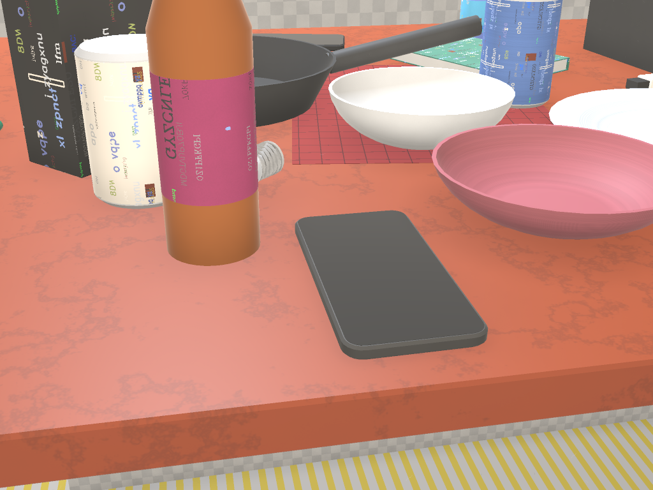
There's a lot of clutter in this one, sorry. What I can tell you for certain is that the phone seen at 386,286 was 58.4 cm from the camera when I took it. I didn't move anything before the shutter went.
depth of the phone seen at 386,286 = 58.4 cm.
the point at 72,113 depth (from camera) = 78.1 cm.
